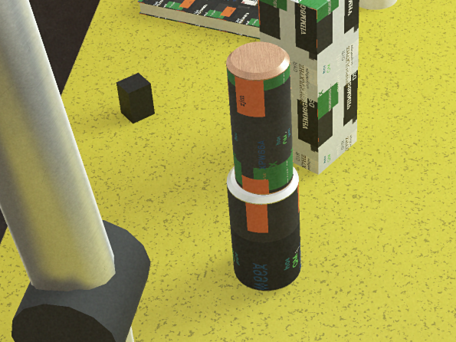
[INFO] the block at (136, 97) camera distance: 125.5 centimetres
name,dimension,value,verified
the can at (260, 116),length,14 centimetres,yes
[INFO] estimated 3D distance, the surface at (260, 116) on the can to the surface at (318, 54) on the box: 19 centimetres
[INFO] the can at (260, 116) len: 14 centimetres
